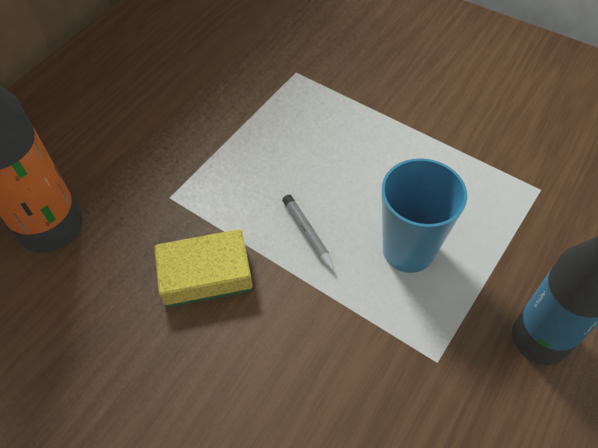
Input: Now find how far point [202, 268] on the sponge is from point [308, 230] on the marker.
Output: 5.1 inches
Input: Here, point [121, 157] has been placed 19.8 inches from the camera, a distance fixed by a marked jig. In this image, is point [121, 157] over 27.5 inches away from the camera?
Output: nope
